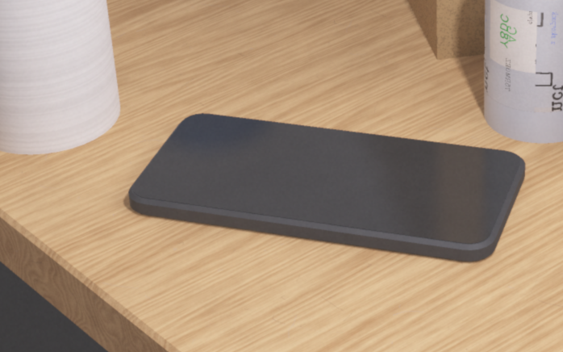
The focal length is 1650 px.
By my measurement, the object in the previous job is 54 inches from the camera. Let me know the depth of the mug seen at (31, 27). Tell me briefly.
Maybe 26.6 inches.

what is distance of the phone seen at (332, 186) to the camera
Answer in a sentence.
It's 25.8 inches away.

